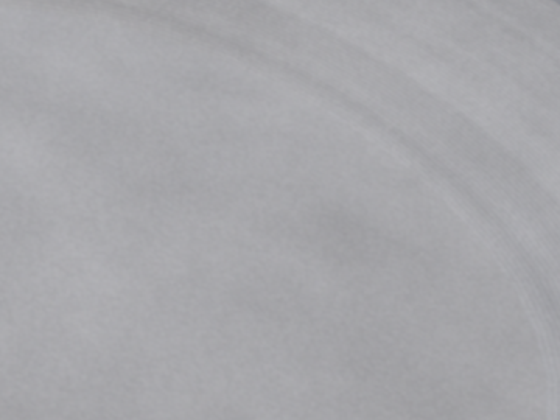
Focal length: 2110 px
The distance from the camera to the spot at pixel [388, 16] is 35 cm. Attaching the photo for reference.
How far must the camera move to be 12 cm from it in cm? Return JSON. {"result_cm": 23}
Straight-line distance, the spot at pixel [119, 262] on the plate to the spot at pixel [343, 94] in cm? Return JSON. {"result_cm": 6.9}
